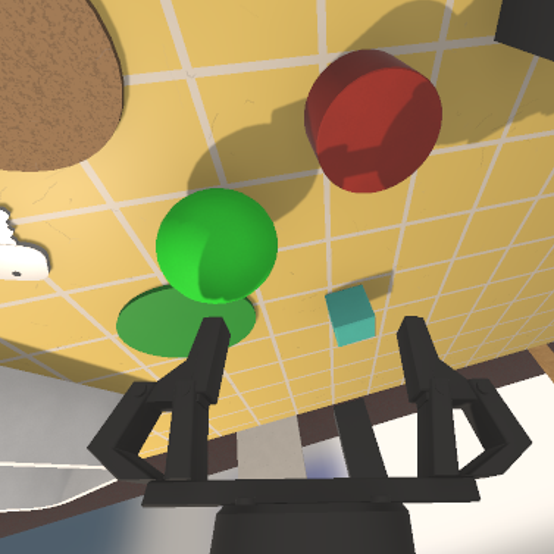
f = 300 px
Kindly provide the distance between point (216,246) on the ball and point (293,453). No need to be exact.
Around 247 cm, point to point.
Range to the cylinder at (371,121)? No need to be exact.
Depth: 11 cm.
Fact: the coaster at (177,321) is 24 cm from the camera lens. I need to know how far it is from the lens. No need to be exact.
Based on your figure, 24 cm.
